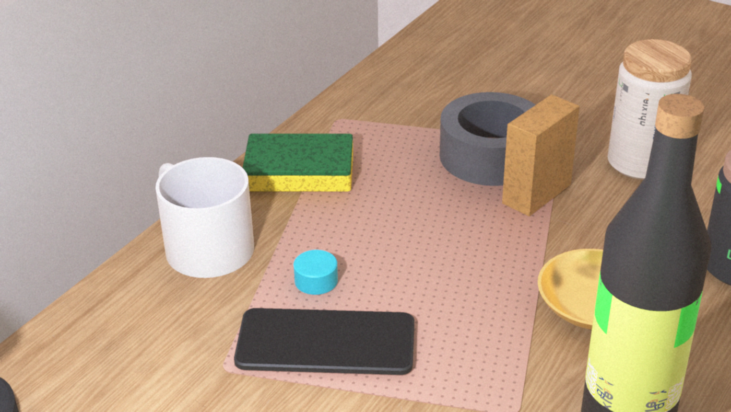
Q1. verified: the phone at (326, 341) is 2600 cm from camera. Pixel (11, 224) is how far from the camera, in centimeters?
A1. The depth is 132.3 cm.

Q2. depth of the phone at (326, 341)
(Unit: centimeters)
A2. Roughly 101.7 cm. The 2600 cm figure must have the wrong number or unit.

